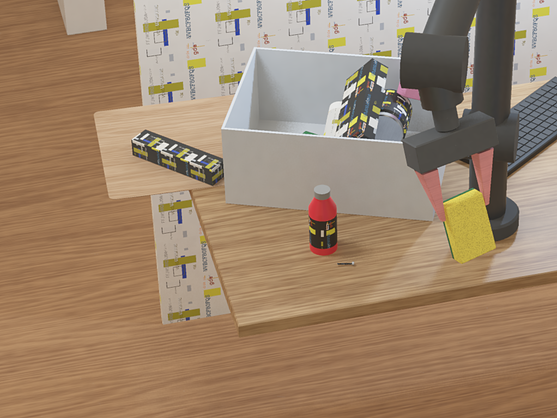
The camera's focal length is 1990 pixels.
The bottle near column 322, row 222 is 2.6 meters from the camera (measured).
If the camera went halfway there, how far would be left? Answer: 1.3 meters
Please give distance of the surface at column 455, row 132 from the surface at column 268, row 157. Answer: 0.43 meters
